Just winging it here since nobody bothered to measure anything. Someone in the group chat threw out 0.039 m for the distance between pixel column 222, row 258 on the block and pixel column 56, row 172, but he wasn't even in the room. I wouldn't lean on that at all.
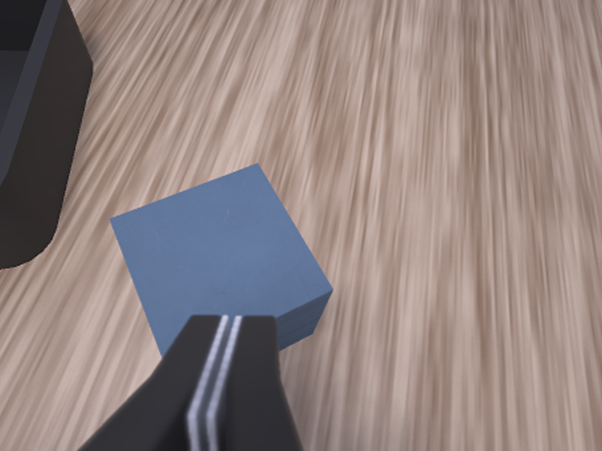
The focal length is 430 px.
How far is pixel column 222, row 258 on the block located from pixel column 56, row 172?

0.11 m.

